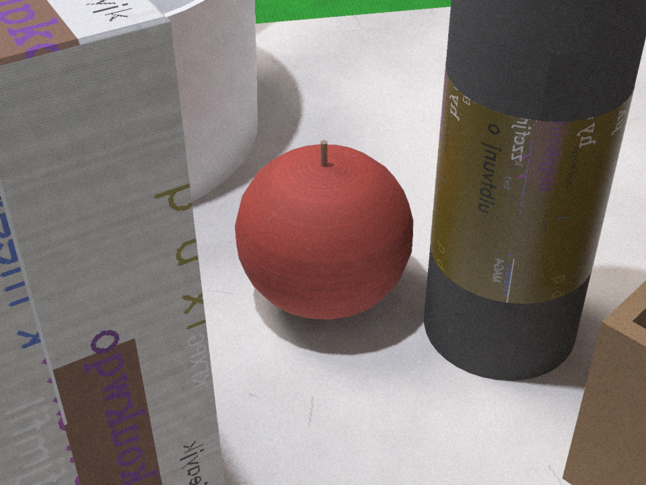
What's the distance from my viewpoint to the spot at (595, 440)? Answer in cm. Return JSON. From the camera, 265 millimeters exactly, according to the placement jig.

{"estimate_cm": 26.5}

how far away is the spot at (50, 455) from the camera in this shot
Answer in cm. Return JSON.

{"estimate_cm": 18.3}

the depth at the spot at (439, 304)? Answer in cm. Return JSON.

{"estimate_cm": 31}

